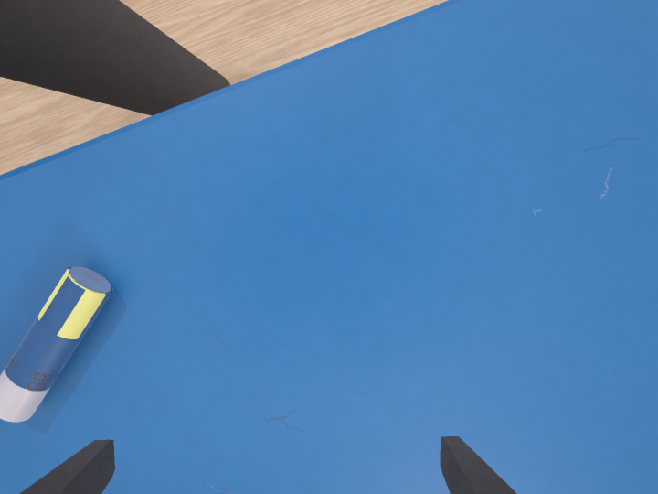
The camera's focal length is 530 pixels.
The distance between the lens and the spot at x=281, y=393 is 16.9 cm.
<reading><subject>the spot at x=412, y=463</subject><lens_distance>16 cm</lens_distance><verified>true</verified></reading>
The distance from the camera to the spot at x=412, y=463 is 16 cm.
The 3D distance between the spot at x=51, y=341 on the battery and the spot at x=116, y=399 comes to 2.8 cm.
